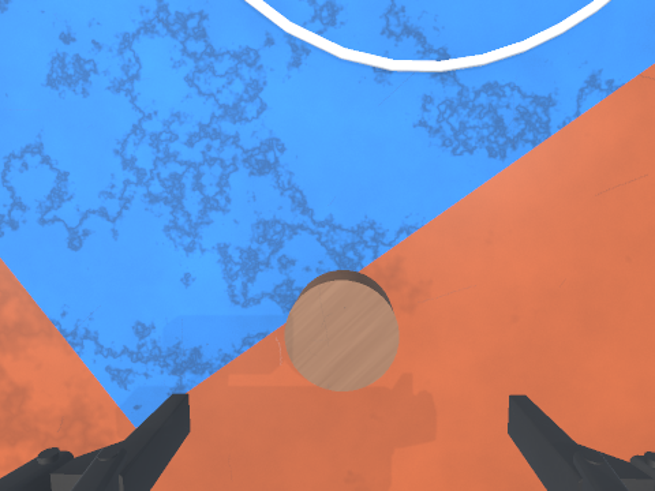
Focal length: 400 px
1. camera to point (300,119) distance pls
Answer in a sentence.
The z-distance from the camera to point (300,119) is 22.1 centimeters.
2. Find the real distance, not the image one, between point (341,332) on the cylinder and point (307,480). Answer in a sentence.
Measured point to point, point (341,332) on the cylinder and point (307,480) are 11.2 centimeters apart.
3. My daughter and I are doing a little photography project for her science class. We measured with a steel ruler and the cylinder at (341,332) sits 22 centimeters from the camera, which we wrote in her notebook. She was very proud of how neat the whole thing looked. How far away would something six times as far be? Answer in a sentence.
That comes to 132 centimeters.
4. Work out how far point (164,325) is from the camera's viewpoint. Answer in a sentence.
Measured from the camera, point (164,325) is 26.2 centimeters away.
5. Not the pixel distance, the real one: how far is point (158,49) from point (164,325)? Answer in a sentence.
The vector from point (158,49) to point (164,325) has a length of 16.9 centimeters.
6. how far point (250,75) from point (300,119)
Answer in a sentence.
Taking depth into account, point (250,75) and point (300,119) are 3.9 centimeters apart.
